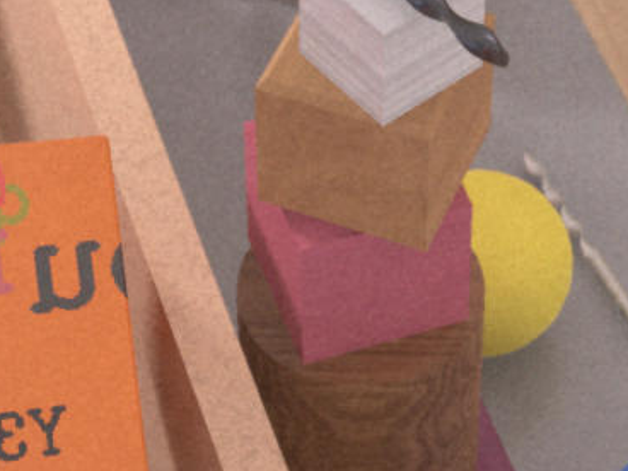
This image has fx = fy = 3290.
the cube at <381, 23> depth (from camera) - 51.7 centimeters
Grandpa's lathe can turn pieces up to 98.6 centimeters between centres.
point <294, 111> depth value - 54 centimeters
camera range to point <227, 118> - 75.3 centimeters
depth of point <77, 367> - 53.5 centimeters
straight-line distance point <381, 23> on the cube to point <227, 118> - 23.8 centimeters
